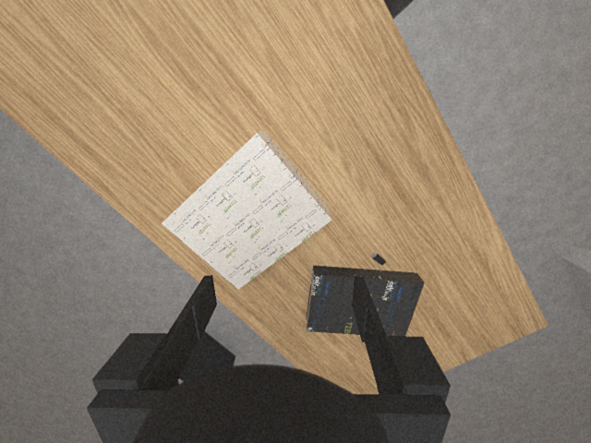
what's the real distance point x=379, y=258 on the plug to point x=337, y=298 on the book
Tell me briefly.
About 0.107 m, straight-line.
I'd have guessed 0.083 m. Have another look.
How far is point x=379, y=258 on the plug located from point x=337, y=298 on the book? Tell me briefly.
It comes to 0.107 m.
